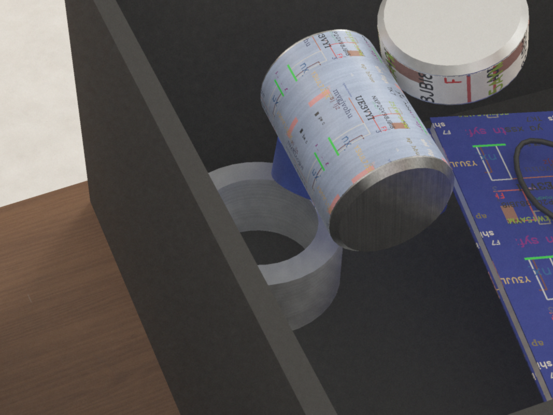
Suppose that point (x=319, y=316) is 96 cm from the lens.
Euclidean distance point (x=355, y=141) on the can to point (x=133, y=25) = 24 cm
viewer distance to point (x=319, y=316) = 96 cm
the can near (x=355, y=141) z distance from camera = 79 cm
